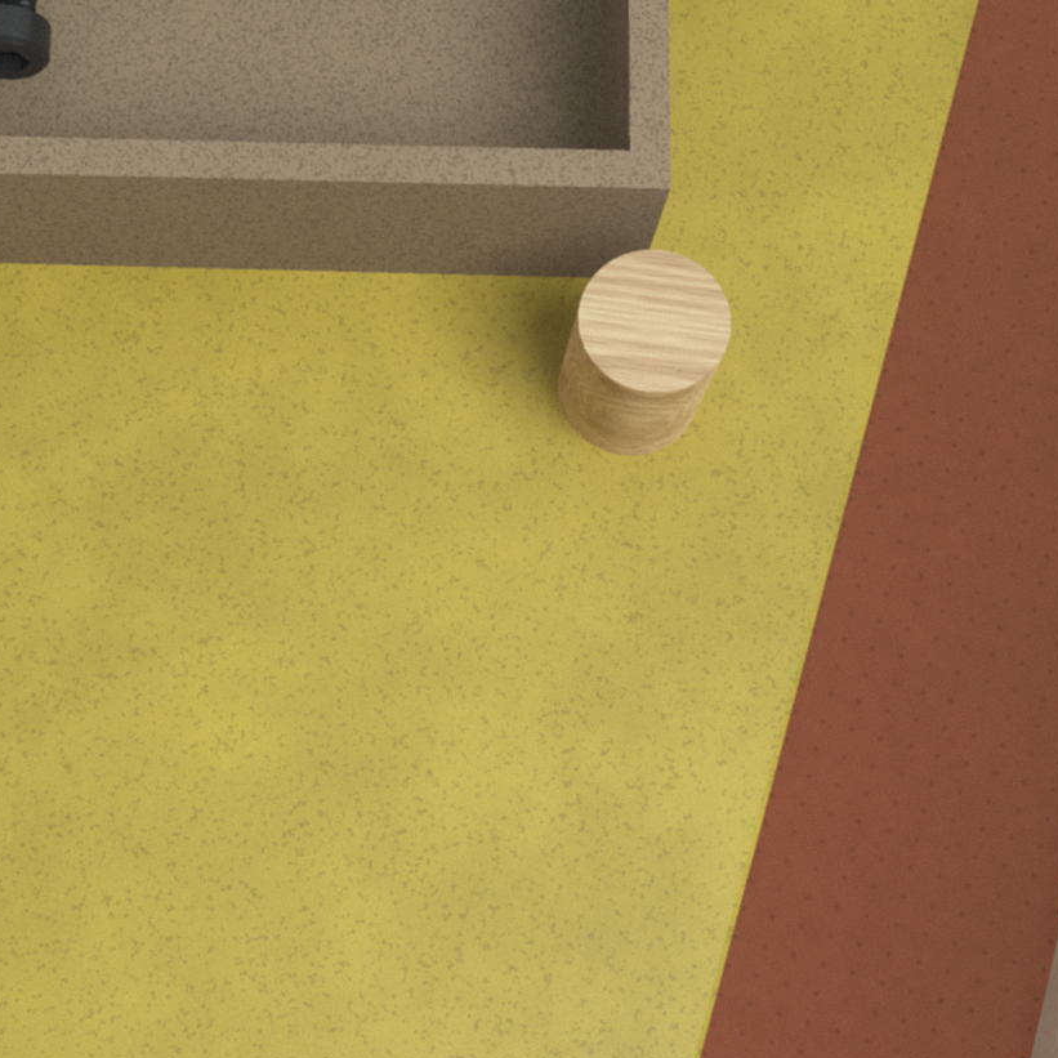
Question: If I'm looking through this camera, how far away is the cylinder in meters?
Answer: 0.716

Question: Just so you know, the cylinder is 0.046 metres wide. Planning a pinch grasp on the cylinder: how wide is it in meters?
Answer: 0.046

